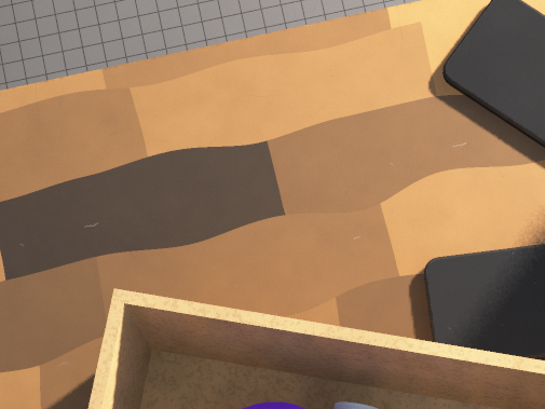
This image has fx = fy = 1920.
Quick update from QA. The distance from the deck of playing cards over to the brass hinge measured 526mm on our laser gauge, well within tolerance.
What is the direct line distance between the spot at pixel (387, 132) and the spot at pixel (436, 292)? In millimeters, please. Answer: approx. 112 millimetres
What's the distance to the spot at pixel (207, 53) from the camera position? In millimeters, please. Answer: approx. 1243 millimetres
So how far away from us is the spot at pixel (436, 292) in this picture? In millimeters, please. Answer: approx. 1177 millimetres
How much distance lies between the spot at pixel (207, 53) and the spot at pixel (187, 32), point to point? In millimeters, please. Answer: approx. 661 millimetres
